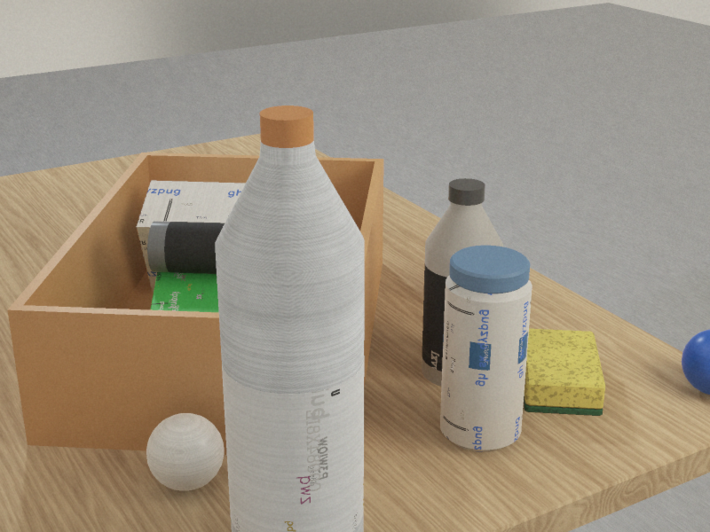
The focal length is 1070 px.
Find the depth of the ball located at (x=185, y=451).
764 millimeters
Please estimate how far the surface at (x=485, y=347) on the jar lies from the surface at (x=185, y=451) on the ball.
232 millimeters
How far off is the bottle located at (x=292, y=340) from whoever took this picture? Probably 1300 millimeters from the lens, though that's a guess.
609 millimeters
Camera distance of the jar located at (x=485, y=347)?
797 millimeters
